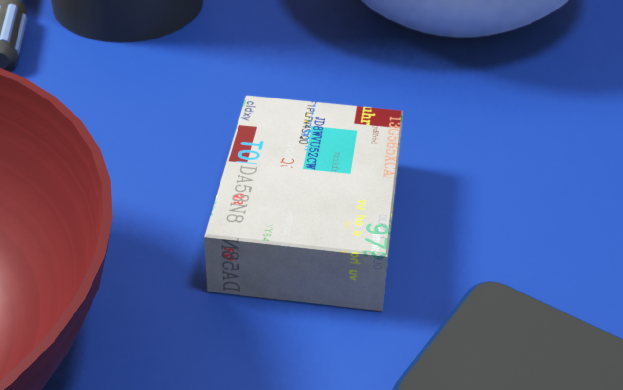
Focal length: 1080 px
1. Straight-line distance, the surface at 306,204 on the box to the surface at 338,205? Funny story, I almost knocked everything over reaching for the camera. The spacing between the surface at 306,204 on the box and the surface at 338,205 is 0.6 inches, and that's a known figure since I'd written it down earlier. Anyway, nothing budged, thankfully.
0.6 inches
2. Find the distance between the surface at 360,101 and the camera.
25.2 inches
